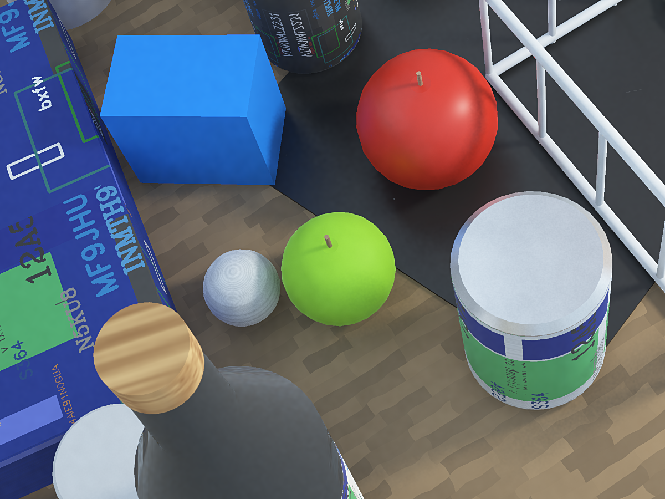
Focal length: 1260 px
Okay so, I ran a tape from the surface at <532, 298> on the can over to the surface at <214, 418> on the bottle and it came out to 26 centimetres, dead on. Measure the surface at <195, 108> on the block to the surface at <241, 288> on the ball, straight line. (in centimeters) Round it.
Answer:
Approximately 13 centimetres.
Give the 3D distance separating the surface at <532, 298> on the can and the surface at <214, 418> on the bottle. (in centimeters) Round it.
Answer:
26 centimetres.
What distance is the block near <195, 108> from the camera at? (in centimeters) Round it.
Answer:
Approximately 86 centimetres.
